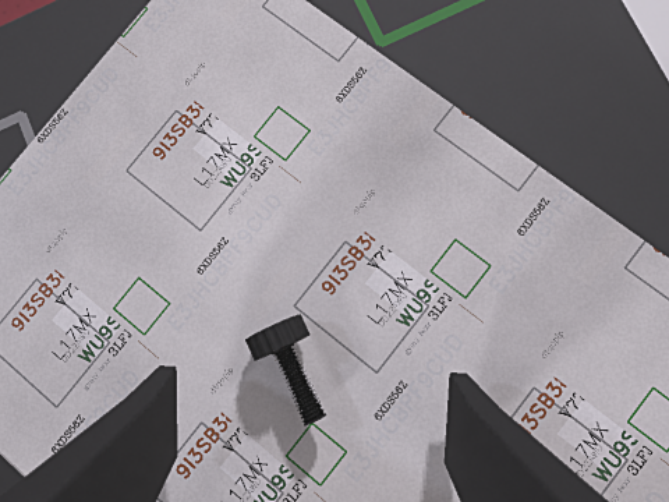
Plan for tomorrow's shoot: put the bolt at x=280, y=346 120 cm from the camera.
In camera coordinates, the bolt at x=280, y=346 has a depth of 13.5 cm.
